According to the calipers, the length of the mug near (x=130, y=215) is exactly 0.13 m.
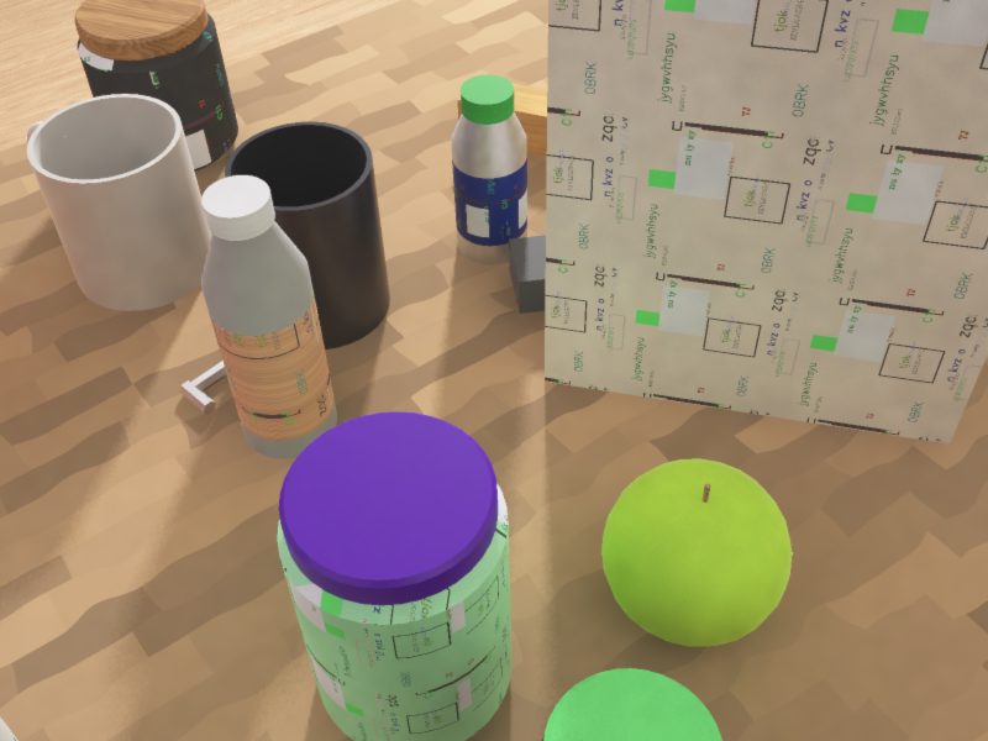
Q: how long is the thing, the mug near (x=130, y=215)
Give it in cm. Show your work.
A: Physical span = 13.0 cm, as given
Answer: 13.0 cm
